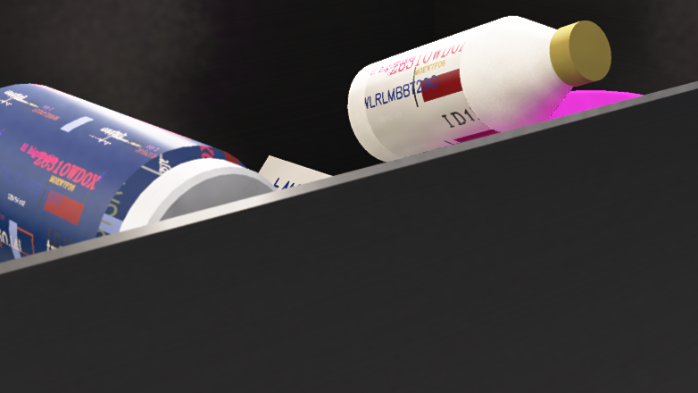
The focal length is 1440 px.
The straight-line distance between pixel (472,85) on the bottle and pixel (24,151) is 11.4in.
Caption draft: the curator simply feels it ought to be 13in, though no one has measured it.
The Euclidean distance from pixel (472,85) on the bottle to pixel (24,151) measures 11.4in.
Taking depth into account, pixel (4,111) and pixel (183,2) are 14in apart.
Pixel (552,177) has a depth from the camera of 20.3in.
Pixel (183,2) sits 34.2in from the camera.
